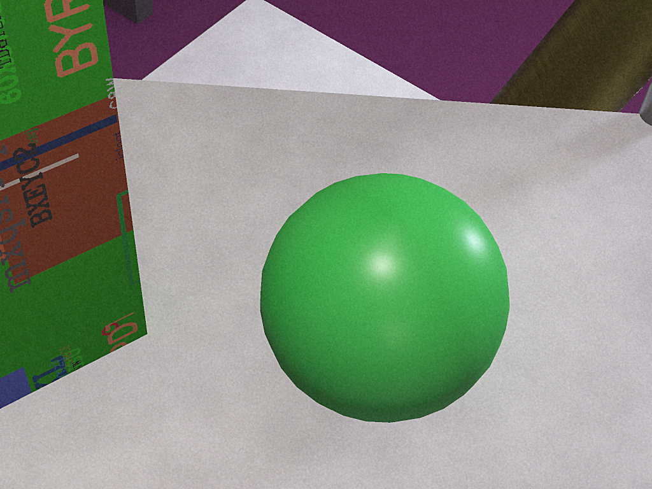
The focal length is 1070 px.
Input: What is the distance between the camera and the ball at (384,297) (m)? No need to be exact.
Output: about 0.28 m
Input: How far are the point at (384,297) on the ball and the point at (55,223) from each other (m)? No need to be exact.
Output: about 0.09 m
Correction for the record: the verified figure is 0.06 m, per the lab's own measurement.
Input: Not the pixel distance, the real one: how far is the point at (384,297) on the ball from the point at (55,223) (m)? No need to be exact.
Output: 0.06 m
